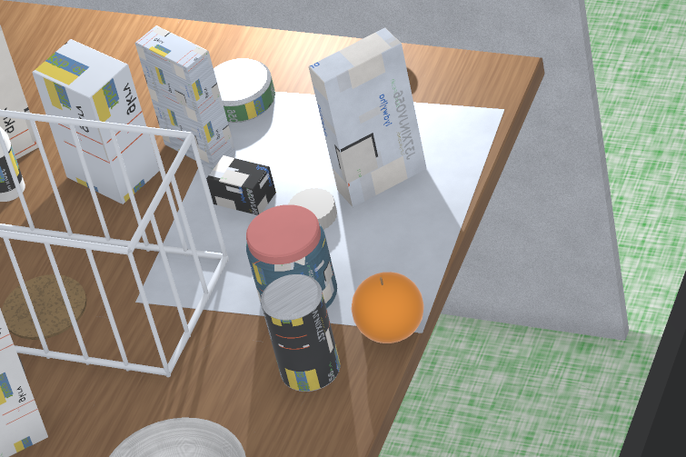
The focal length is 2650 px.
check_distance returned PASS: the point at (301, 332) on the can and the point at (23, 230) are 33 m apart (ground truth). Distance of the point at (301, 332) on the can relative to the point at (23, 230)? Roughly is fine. About 0.5 m, going by the photo. Is 33 m a typo?
